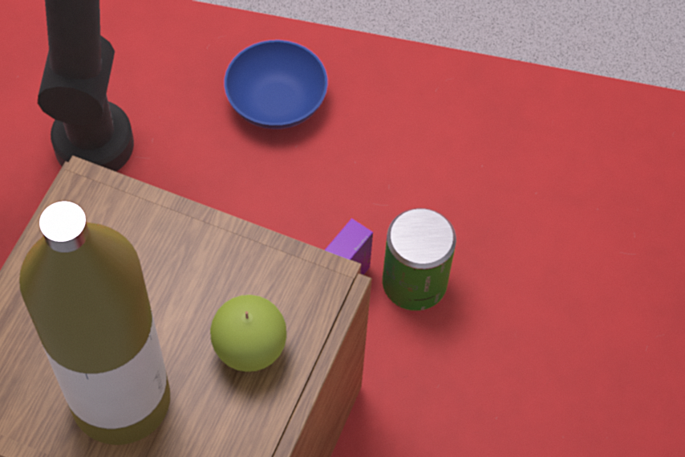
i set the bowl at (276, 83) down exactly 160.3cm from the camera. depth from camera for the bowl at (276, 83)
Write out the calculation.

Distance from the camera: about 160.3 cm, as given
No estimate is needed, so the answer is 160.3 cm.
